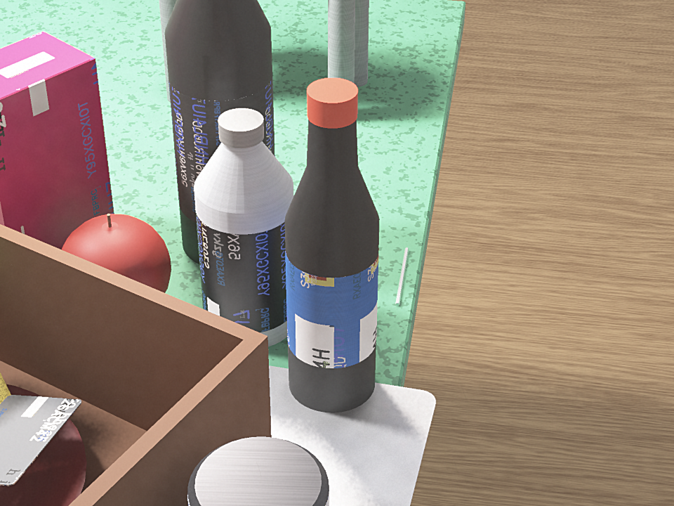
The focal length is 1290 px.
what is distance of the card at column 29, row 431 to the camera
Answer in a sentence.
That's 78 centimeters.
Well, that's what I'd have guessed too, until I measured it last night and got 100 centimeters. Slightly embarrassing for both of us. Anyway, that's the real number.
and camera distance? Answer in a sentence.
It's 100 centimeters away.
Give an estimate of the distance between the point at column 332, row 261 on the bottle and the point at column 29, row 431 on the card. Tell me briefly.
27 centimeters
